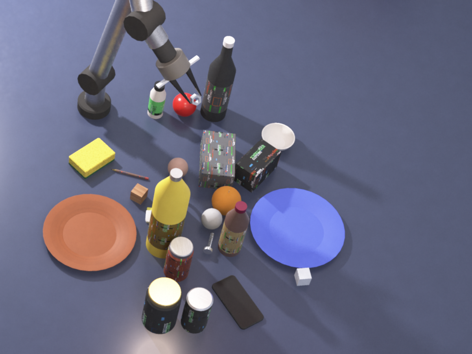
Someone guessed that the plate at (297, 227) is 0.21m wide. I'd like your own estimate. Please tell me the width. about 0.26m
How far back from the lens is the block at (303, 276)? about 2.65m
